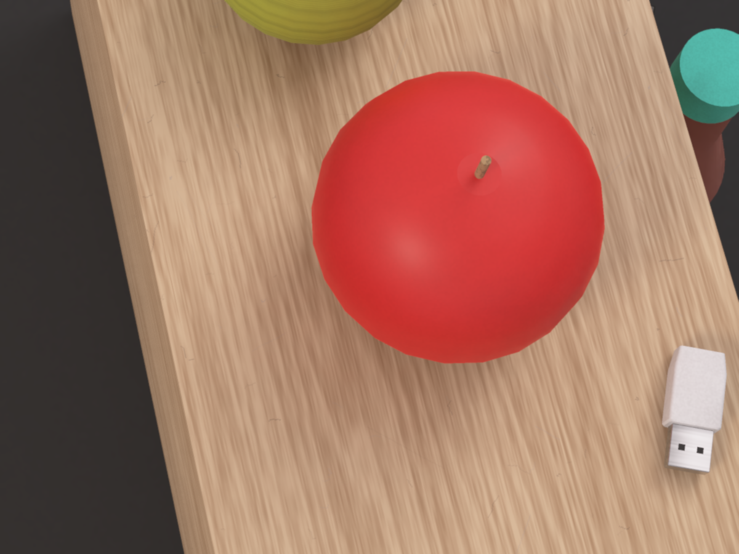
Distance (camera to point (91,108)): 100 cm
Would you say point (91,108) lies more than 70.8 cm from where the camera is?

Yes.

